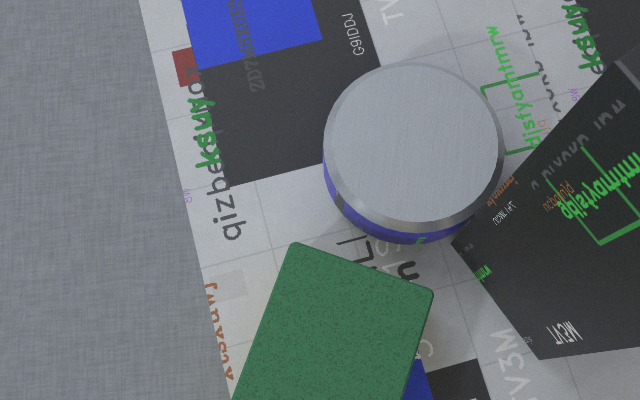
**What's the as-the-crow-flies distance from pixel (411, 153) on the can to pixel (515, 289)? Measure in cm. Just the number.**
8

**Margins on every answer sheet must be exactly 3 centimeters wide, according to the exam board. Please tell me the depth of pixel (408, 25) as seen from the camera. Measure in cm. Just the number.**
37

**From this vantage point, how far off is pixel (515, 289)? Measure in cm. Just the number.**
29

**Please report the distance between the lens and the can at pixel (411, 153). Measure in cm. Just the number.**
31

